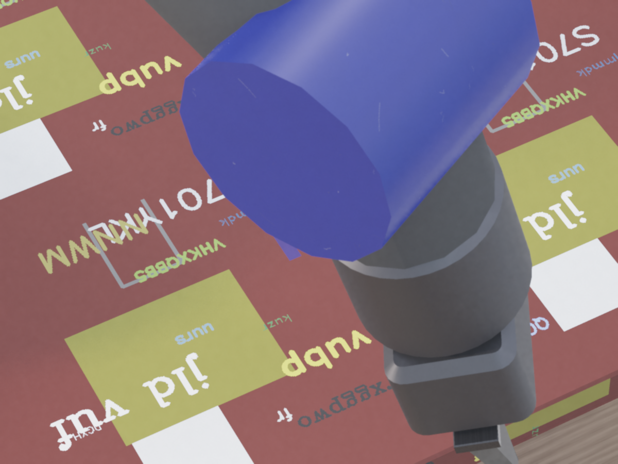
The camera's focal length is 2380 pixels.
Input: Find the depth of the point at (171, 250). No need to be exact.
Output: 152cm
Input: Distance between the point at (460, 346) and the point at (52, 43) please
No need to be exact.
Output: 80cm
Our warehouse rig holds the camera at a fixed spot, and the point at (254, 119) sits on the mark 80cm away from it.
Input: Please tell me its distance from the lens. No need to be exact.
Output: 80cm
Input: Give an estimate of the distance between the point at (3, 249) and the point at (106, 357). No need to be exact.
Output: 11cm
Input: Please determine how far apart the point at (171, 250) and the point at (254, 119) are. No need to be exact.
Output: 74cm
